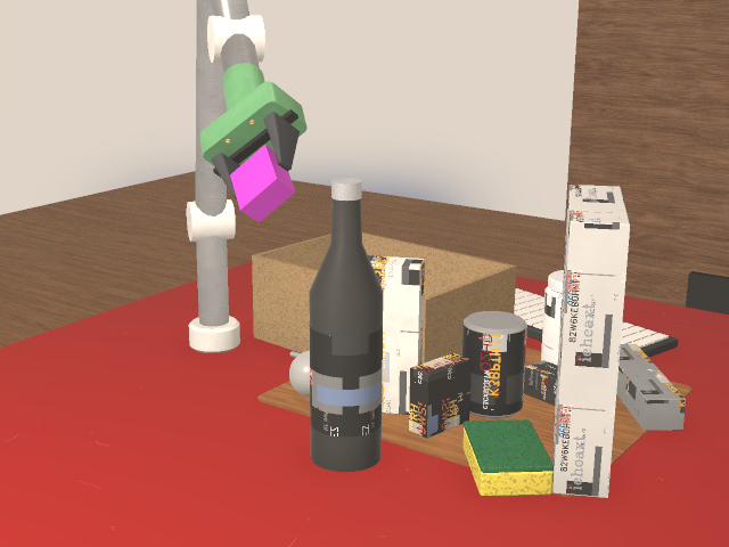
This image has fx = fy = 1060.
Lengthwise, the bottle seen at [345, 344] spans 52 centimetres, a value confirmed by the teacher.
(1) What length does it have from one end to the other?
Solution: 52 centimetres
